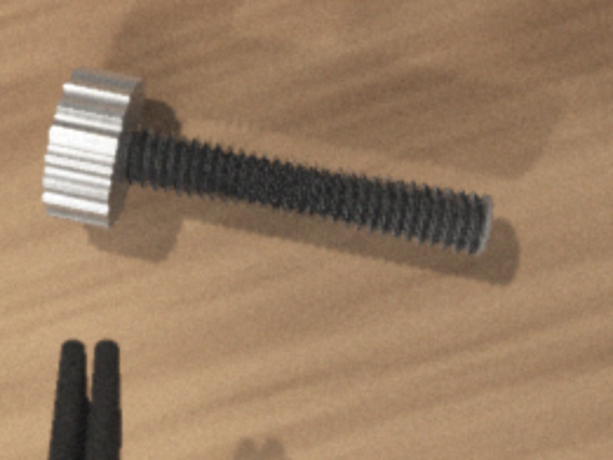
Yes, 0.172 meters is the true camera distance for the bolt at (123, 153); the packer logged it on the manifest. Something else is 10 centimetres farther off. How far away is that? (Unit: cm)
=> 27.2 centimetres
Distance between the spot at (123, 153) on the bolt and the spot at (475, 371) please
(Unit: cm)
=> 6.8 centimetres
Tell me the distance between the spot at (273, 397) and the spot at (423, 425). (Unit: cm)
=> 2.5 centimetres
